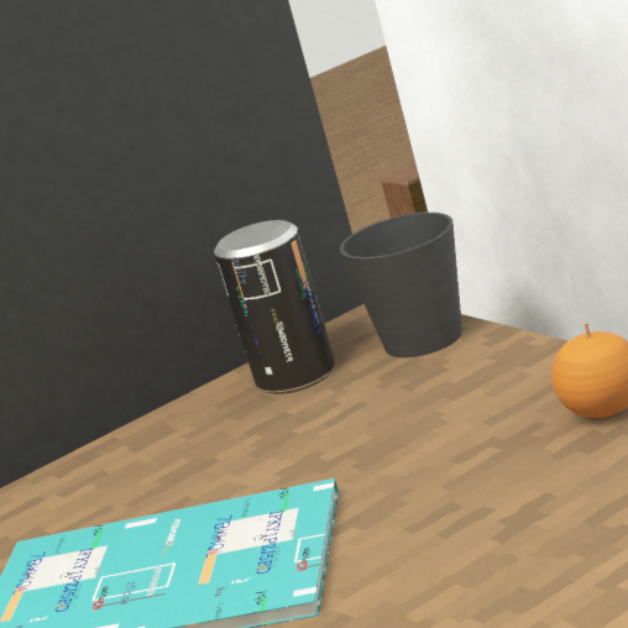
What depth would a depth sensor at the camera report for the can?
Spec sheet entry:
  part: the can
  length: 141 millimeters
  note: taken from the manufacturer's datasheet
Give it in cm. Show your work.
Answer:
True span = 14.1 cm (given)
Opposite edges: (251, 226), (299, 389)
Span in pixels = sqrt((299 - 251)^2 + (389 - 226)^2) = 170 px
Focal length: about 1680 px
Distance = focal length * true span / span in pixels = 1680 * 14.1 / 170 = 139.3 cm
